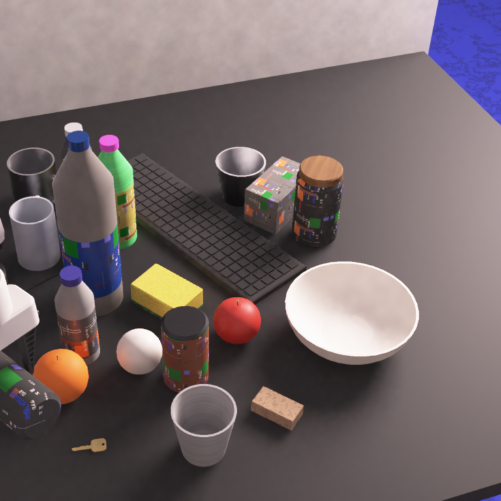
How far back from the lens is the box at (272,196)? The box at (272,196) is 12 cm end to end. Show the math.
True size ≈ 12.0 cm (from the question)
Edge pixels: (265, 229), (274, 163)
Size in the image = sqrt((274 - 265)^2 + (229 - 163)^2) = 67 px
Focal length ≈ 870 px
Depth = focal length * true size / size in the image = 870 * 12.0 / 67 = 155.8 cm
